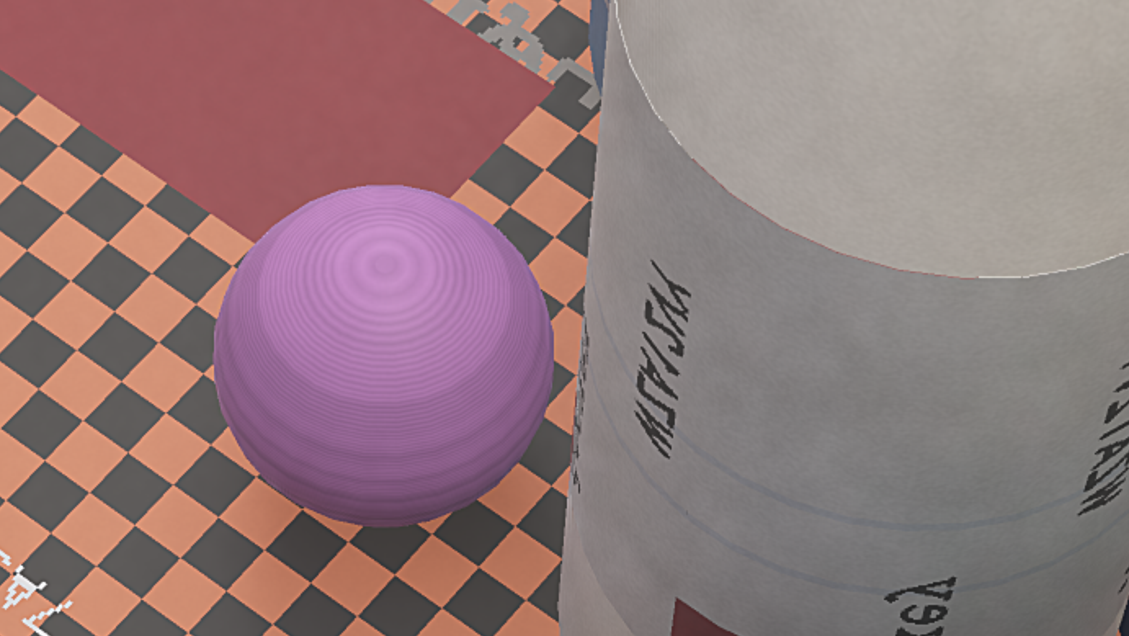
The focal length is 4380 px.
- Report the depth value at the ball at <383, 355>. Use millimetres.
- about 579 mm
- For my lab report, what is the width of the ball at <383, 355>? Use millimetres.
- about 46 mm
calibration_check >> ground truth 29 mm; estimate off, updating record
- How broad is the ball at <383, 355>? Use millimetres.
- 29 mm
